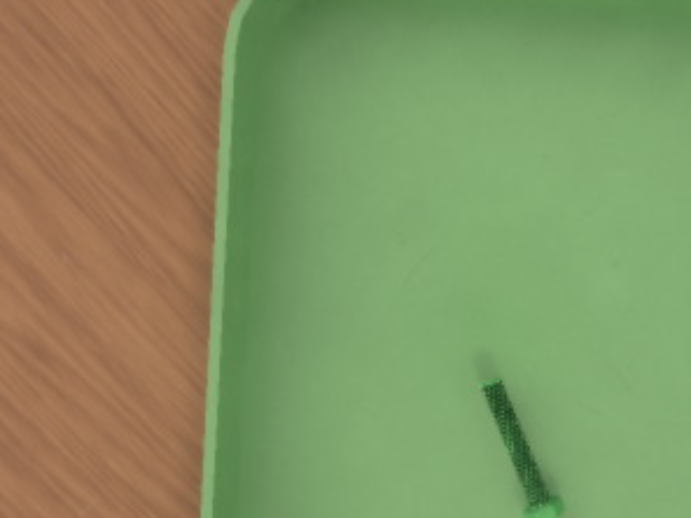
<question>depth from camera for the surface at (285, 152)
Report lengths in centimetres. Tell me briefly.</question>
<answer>Somewhere near 29.6 centimeters.</answer>
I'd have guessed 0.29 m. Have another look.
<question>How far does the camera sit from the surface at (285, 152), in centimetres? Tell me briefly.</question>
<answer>29.6 centimeters.</answer>
